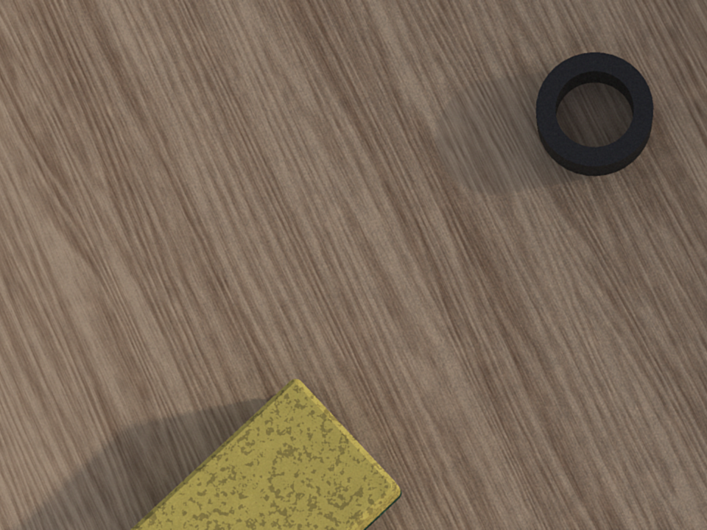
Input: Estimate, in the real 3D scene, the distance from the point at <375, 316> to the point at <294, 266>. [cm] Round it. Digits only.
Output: 4
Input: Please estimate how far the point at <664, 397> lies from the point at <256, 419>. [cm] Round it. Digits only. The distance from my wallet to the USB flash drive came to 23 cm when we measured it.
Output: 17
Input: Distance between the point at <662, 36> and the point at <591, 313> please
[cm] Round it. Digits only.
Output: 12
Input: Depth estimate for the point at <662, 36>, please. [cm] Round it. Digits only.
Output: 105
